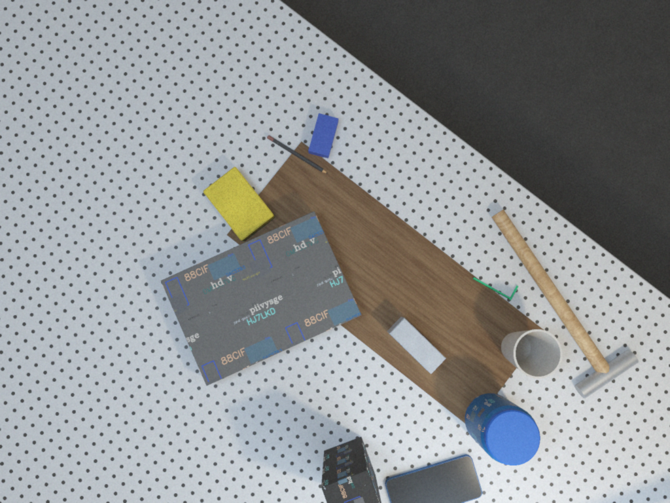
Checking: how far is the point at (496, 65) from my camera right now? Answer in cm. 181.3 cm
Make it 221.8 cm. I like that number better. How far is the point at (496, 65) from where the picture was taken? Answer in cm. 181.3 cm
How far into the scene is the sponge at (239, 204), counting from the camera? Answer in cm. 105.6 cm
